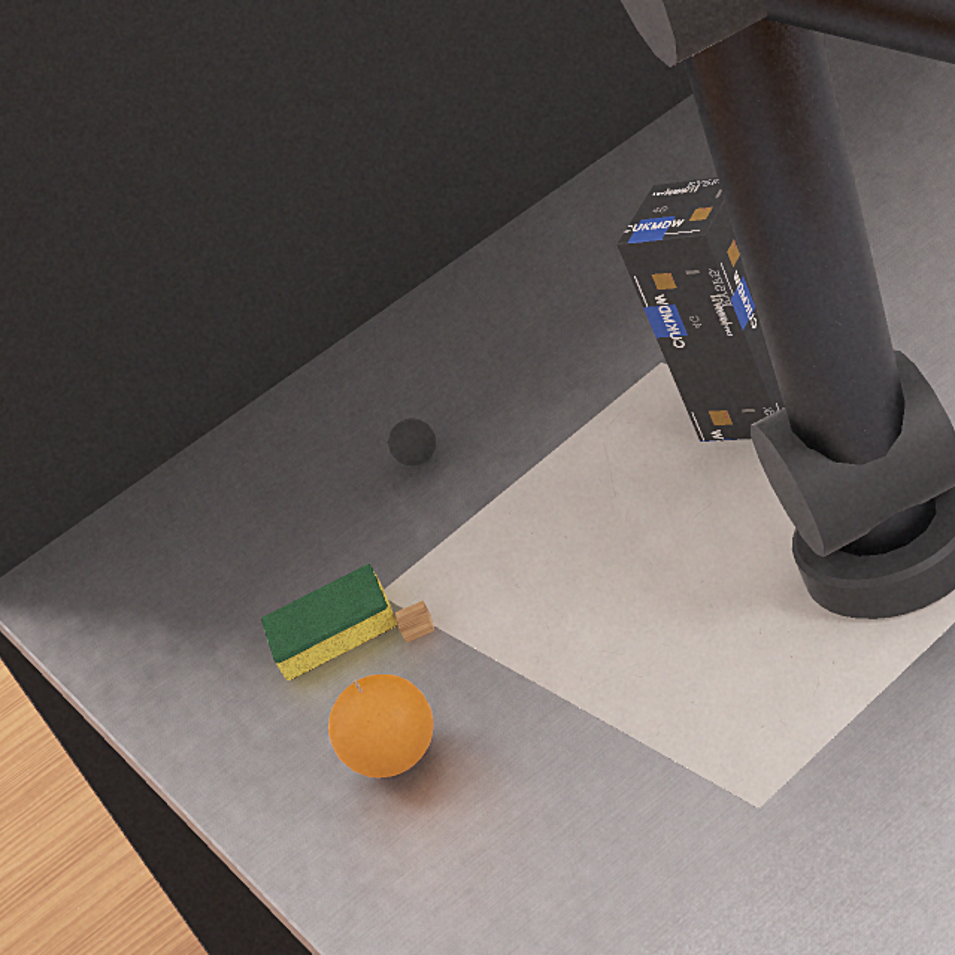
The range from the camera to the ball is 1.8 metres.
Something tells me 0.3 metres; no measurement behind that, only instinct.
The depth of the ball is 1.8 metres.
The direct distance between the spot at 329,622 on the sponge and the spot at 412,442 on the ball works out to 0.2 metres.
